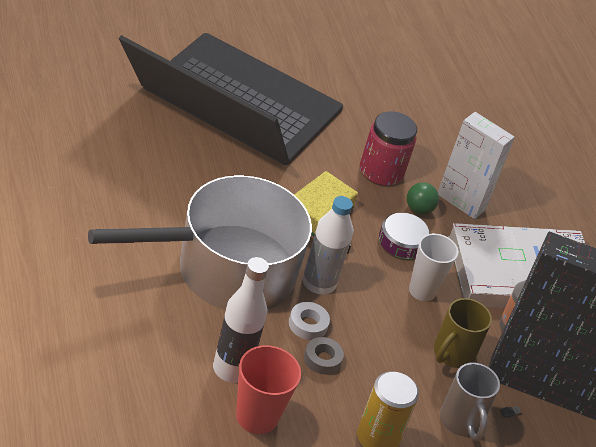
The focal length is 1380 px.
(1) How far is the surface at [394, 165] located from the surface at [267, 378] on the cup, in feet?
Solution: 1.8
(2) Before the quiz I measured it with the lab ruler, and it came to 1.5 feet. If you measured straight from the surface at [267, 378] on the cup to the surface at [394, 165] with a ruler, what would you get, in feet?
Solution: 1.5
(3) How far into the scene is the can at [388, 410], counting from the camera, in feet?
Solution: 5.3
